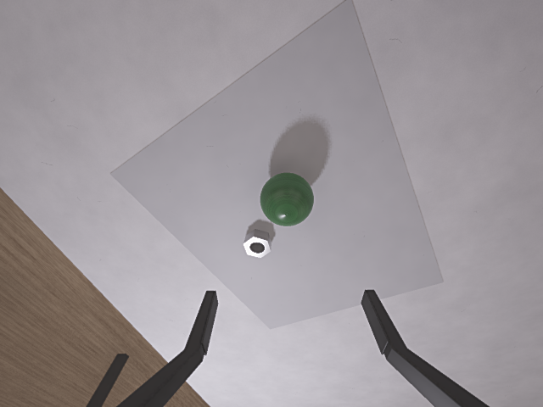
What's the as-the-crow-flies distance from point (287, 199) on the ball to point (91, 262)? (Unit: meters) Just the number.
0.35
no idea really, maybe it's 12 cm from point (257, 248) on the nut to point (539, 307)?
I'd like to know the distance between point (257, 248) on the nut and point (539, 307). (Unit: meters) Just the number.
0.443
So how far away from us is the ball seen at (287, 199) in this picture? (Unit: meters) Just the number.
0.207
